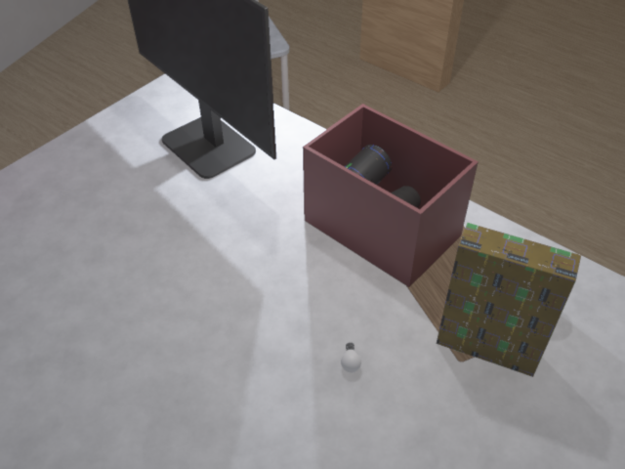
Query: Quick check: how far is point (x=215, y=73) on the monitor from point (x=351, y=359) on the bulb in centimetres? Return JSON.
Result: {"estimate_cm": 70.6}
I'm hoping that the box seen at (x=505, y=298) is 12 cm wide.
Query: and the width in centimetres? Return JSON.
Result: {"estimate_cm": 18.8}
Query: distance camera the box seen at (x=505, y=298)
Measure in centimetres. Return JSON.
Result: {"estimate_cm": 113.7}
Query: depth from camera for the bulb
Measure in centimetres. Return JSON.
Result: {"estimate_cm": 124.1}
